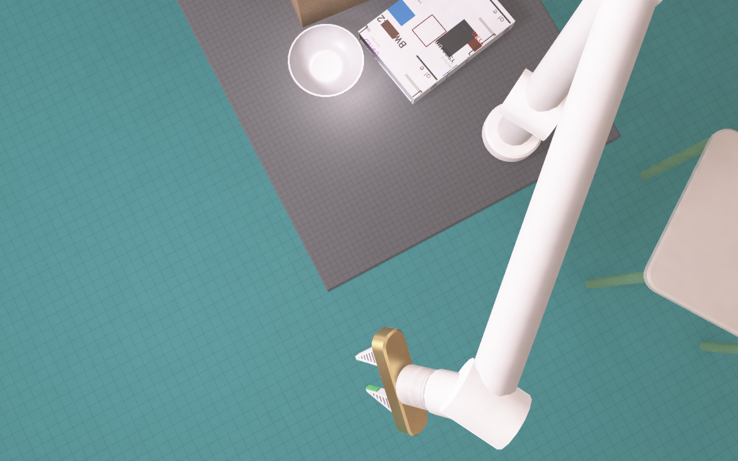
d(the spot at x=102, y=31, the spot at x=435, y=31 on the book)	139.2 cm
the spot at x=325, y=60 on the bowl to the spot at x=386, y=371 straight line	56.9 cm
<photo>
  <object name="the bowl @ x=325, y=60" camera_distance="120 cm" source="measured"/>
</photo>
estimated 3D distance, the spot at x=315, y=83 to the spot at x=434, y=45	21.4 cm
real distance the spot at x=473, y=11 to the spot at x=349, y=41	21.9 cm
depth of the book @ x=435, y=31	118.3 cm
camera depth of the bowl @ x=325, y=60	120 cm
